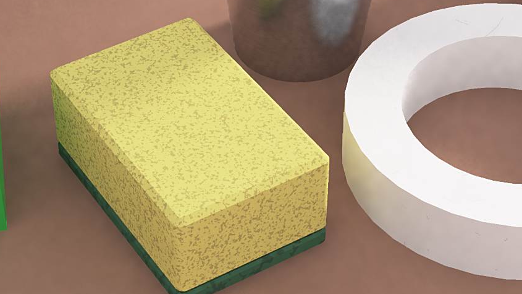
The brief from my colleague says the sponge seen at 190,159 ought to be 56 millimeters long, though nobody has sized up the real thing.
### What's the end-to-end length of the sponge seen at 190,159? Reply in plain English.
That's around 93 millimeters.

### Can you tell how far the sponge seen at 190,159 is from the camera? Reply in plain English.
Roughly 462 millimeters from the viewpoint.

